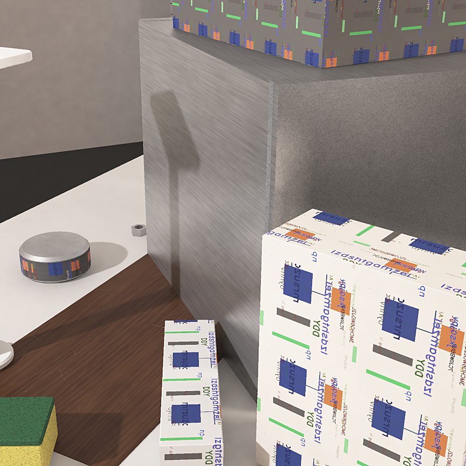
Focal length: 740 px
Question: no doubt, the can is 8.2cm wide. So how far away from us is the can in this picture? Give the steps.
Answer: Physical size ≈ 8.2 cm (your figure)
Endpoints: (20, 260), (89, 254)
Apparent size = √((89 − 20)² + (260 − 254)²) = 69 px
Distance from the camera = focal length × physical size ÷ apparent size = 740 × 8.2 ÷ 69 = 87.9 cm
